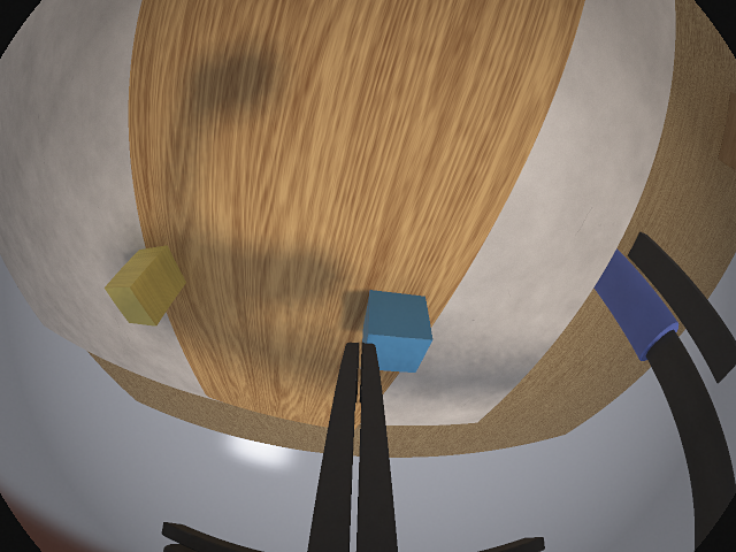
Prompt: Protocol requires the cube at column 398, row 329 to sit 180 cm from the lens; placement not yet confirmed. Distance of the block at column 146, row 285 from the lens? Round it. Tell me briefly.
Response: Looks like 14 cm.

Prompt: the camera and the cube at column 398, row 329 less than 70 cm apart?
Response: Yes.

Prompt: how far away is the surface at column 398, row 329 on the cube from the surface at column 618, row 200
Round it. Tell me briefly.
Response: Around 19 cm, point to point.

